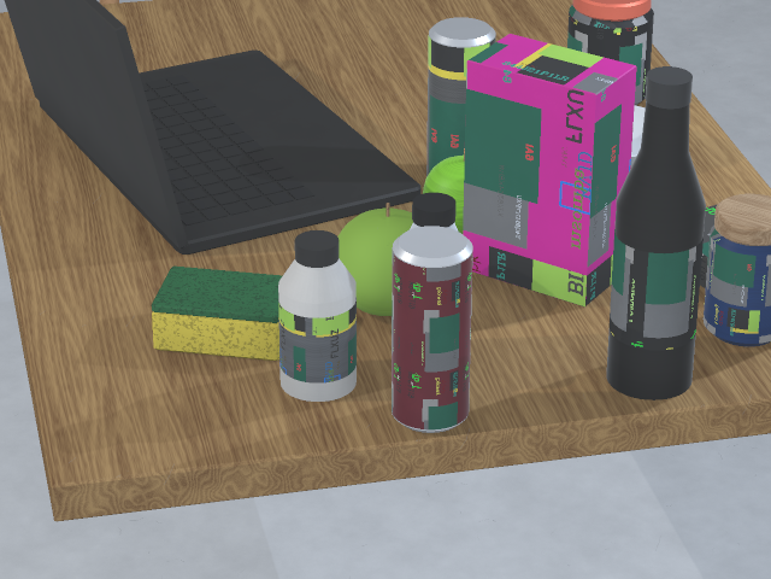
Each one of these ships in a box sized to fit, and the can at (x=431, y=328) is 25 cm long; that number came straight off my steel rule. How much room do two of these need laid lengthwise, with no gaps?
Going by the figure you gave, it's 50 cm.
